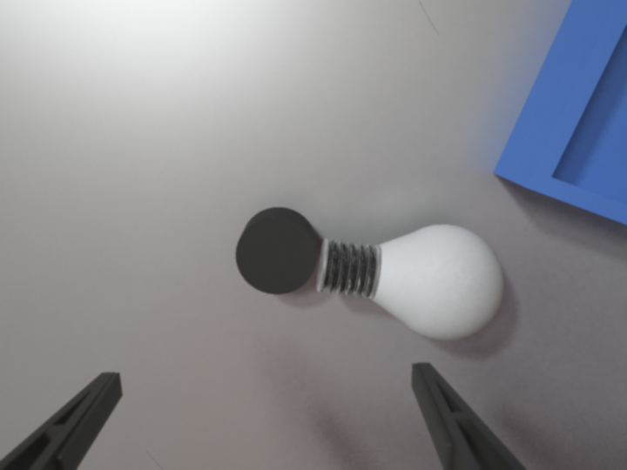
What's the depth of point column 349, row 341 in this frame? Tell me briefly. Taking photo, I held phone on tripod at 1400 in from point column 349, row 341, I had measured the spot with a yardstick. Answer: 1400 in can't be right. It looks like about 10.7 in.
